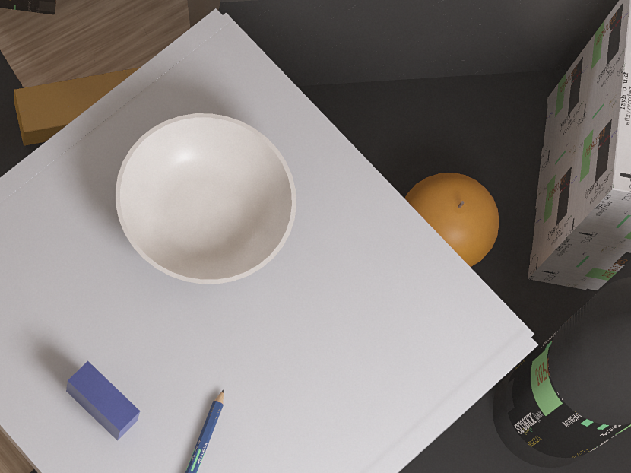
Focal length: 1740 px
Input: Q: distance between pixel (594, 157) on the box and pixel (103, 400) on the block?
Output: 0.453m
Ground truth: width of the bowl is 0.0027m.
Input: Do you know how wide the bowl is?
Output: I think there's been a mix-up: it looks like 0.119m, not 0.0027m.
